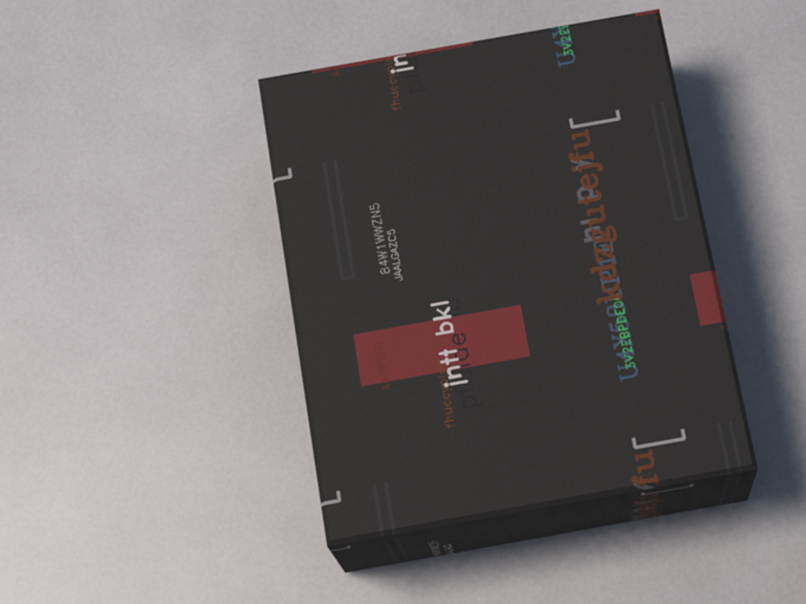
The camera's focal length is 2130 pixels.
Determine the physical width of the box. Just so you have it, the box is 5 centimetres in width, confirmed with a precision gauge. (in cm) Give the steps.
Real size = 5.0 cm (as stated)
There's nothing to calculate: the width is 5.0 cm.
